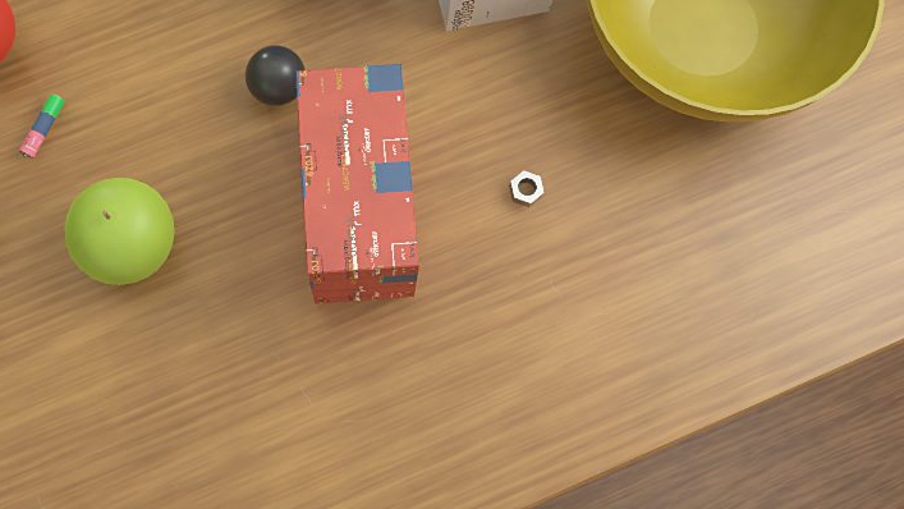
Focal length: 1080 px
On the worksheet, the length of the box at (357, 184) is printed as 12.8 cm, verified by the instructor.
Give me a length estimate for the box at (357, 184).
12.8 cm
